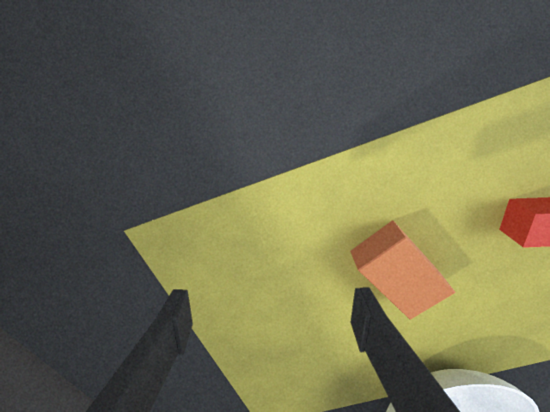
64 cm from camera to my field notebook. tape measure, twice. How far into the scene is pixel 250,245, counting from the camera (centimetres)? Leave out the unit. 26.9
